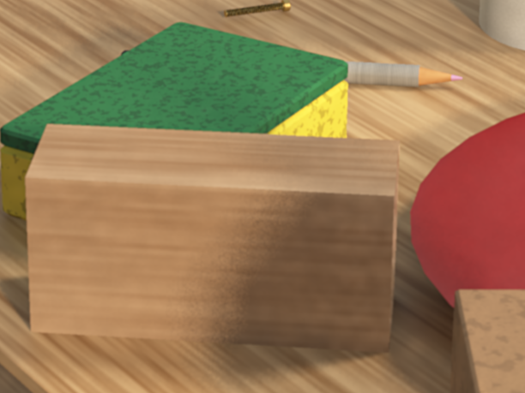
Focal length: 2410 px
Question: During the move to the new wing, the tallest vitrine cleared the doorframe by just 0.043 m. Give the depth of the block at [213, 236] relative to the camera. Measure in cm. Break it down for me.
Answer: True size ≈ 10.4 cm
Edges: (28, 229), (394, 246)
Apparent size = √((394 - 28)² + (246 - 229)²) = 366 px
Distance = focal length · true size / apparent size = 2410 · 10.4 / 366 = 68.5 cm
